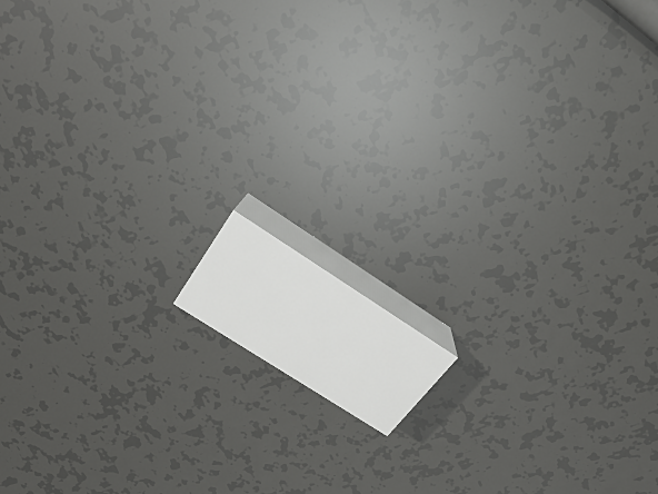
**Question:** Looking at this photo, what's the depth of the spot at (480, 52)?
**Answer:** 118 mm

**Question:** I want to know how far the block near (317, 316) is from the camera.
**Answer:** 126 mm

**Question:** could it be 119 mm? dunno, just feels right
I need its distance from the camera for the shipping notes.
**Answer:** 126 mm

